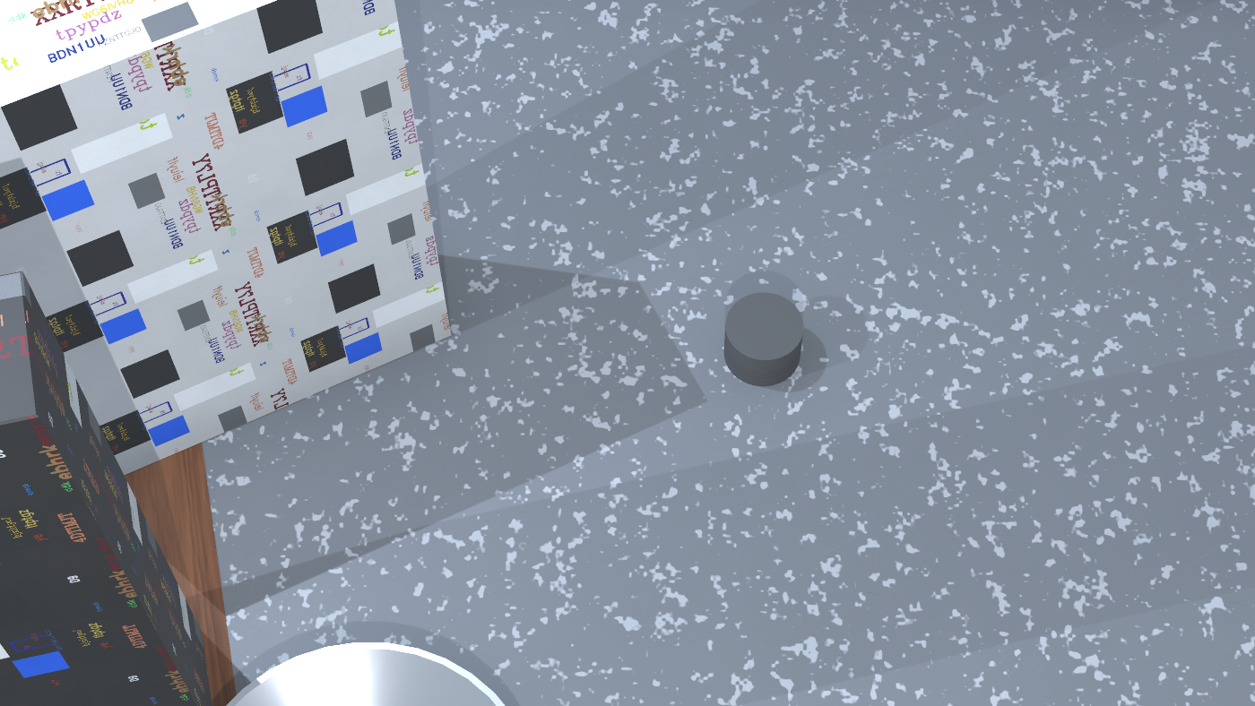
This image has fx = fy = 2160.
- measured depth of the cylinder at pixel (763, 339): 1010 mm.
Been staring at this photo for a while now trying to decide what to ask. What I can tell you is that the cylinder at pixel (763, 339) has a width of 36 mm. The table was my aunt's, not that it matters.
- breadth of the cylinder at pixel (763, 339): 36 mm.
